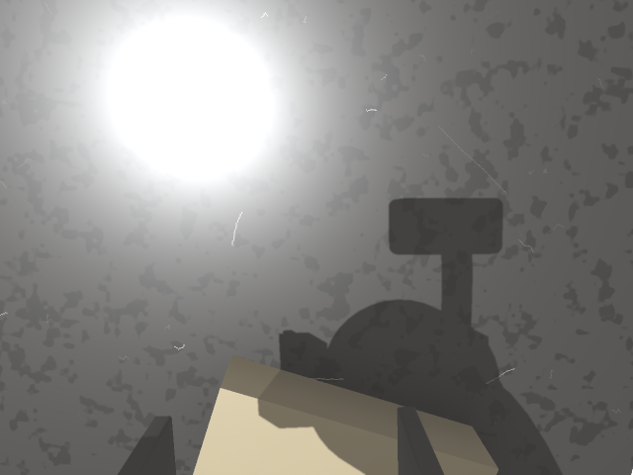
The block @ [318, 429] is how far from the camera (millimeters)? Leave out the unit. 238
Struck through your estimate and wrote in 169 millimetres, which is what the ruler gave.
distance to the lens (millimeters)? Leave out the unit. 169
